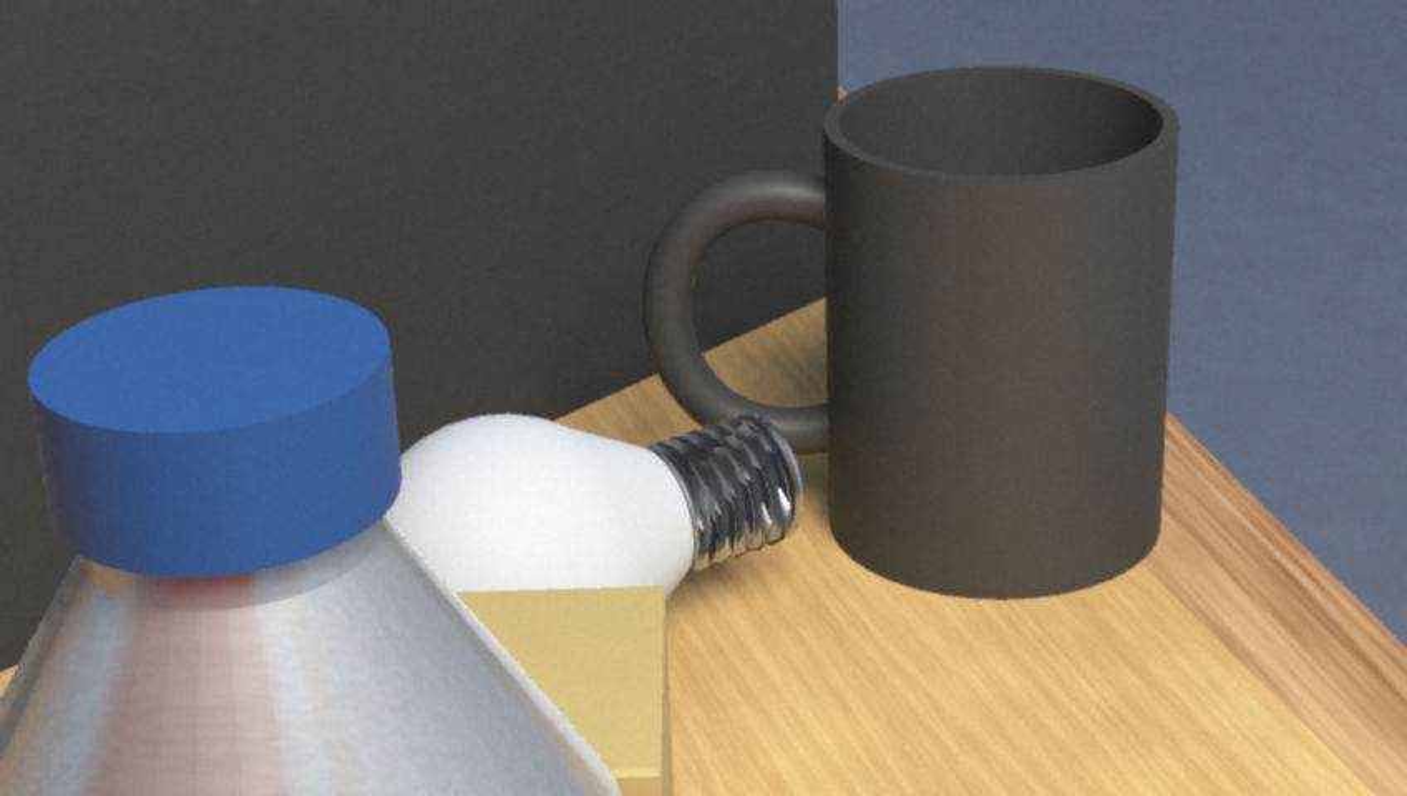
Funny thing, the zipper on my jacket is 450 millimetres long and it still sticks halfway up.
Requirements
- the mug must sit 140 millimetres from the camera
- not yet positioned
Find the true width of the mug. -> 103 millimetres
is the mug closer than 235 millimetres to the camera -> Nope
